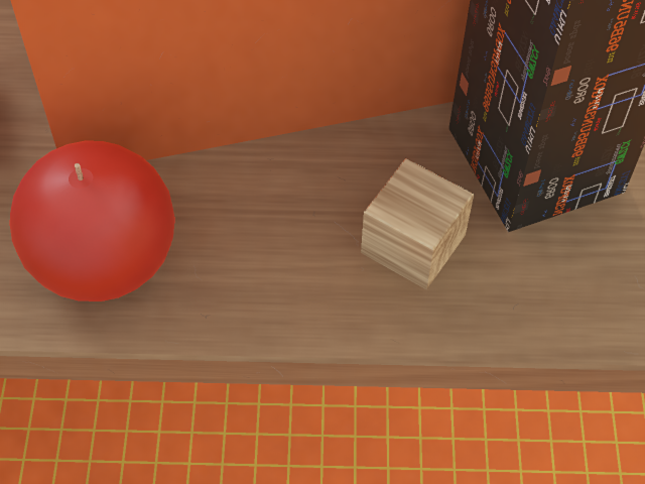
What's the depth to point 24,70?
Approximately 26.5 inches.
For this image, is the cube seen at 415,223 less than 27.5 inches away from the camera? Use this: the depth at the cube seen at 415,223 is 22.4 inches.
Yes.
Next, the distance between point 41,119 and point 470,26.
Approximately 9.8 inches.
